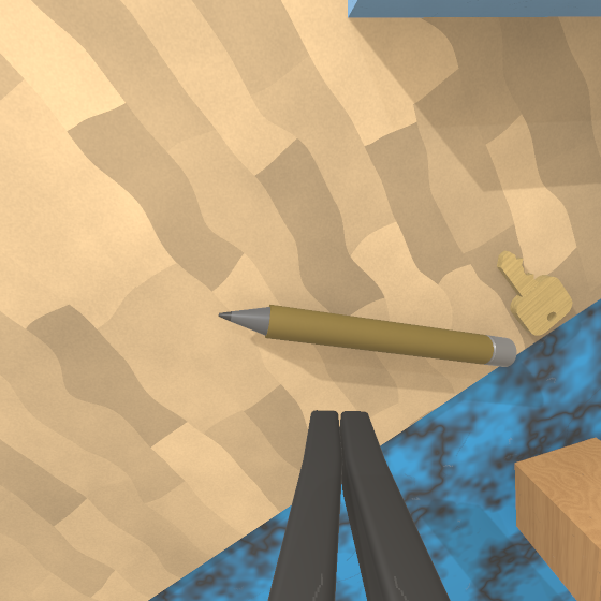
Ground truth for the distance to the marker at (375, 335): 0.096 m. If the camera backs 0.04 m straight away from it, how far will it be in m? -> 0.136 m
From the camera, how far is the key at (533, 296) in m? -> 0.107 m
